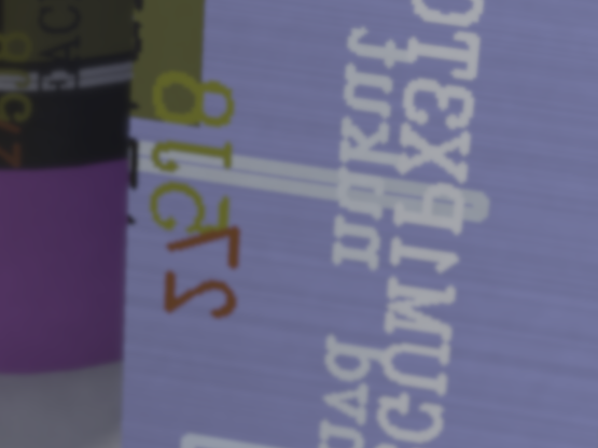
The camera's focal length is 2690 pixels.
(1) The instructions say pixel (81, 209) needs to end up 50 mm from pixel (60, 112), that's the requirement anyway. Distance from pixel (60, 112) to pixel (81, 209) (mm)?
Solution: I'd say 19 mm.
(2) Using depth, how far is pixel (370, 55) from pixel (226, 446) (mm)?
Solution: roughly 63 mm
